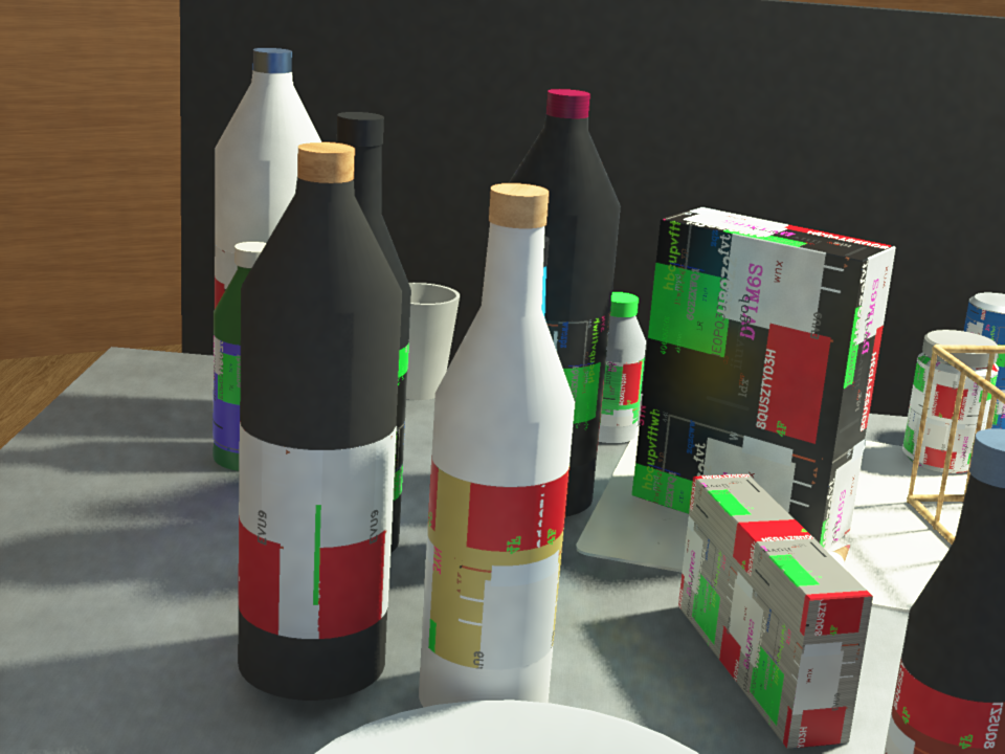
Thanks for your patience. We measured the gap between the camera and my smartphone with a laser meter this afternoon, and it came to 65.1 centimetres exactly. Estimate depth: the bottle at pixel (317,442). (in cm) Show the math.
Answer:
True span ≈ 8.5 cm
Endpoints: (240, 420), (395, 422)
Span in the image = √((395 - 240)² + (422 - 420)²) = 155 px
Focal length ≈ 1460 px
Distance = focal length × true span / span in the image = 1460 × 8.5 / 155 = 80.1 cm
